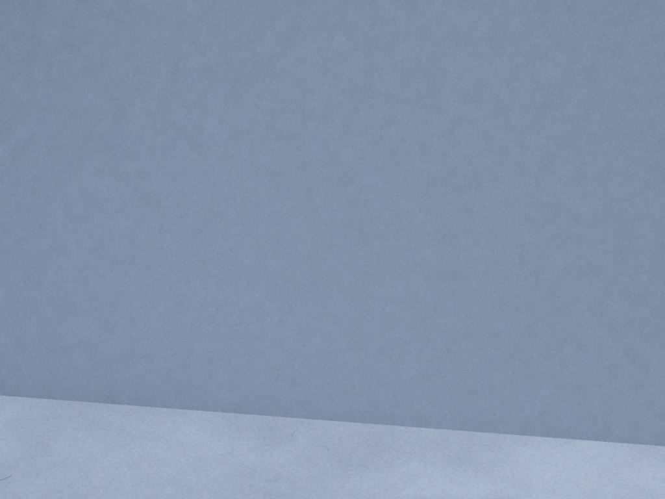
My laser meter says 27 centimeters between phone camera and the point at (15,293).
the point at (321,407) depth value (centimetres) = 27
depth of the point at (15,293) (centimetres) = 27
